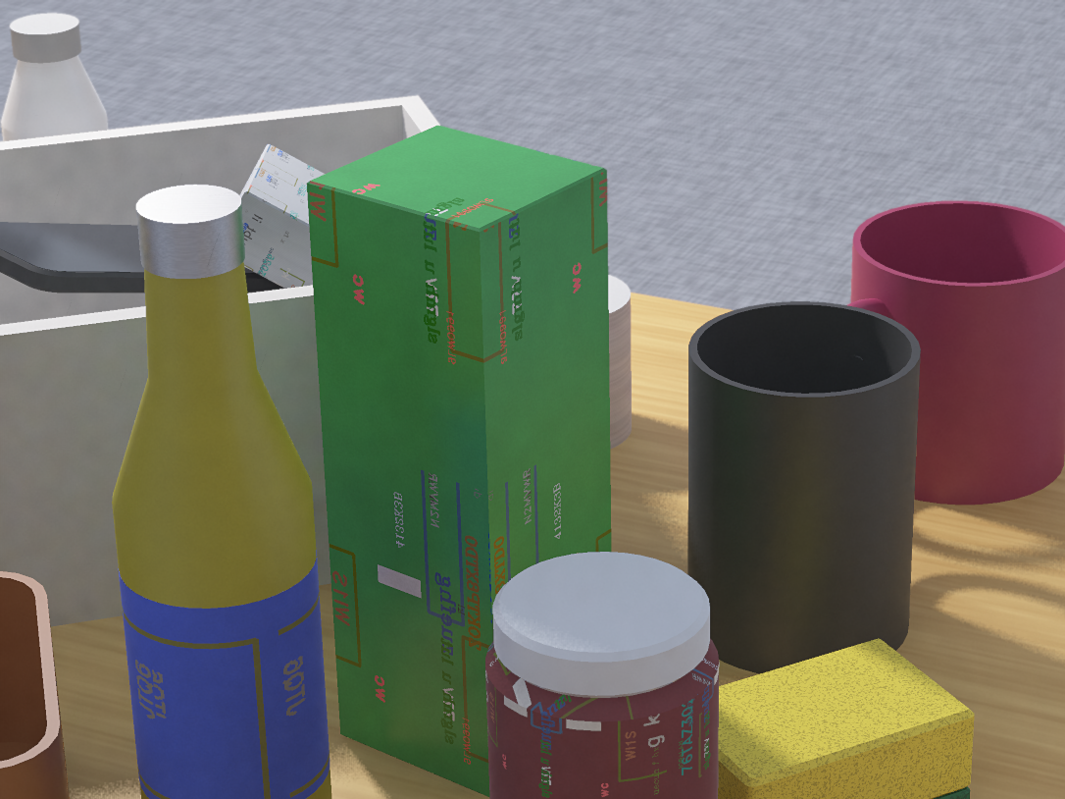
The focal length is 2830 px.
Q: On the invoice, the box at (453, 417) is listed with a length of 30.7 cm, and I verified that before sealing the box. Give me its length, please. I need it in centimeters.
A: 30.7 cm.
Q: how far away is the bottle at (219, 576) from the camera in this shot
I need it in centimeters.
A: 116 cm.
